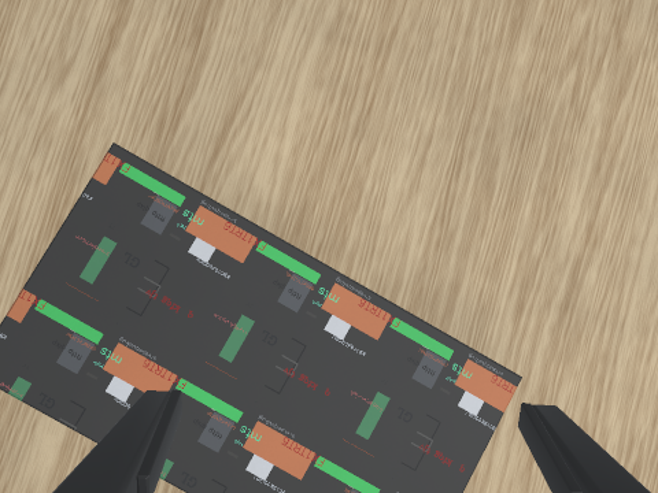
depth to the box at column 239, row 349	23.8 cm.
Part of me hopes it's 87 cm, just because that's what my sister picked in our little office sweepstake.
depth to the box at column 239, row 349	23.8 cm.
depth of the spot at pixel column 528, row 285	32.8 cm.
